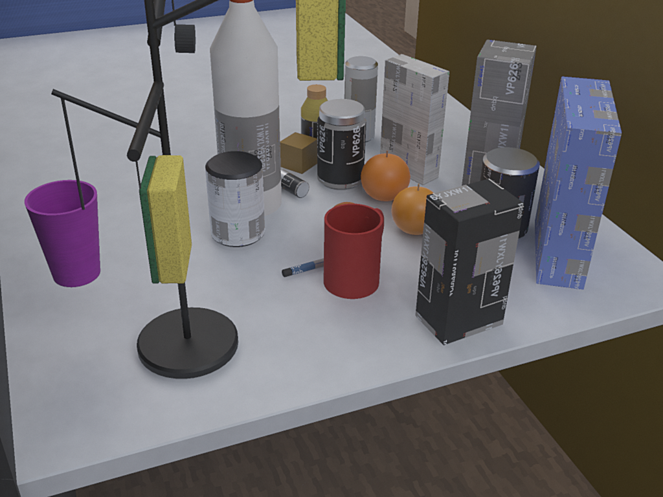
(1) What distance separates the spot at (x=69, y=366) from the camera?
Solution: About 863mm.
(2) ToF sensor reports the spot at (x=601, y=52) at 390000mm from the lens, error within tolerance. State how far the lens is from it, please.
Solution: About 1443mm, going by the photo. Is 390000mm a typo?
